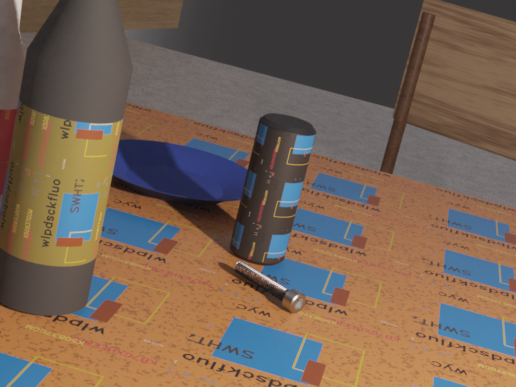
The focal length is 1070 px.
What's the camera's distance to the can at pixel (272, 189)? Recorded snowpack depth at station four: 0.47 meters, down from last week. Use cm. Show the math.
Real size ≈ 13.9 cm
Edges: (253, 263), (290, 116)
Apparent size = sqrt((290 - 253)^2 + (263 - 116)^2) = 152 px
Depth = focal length * real size / apparent size = 1070 * 13.9 / 152 = 97.8 cm
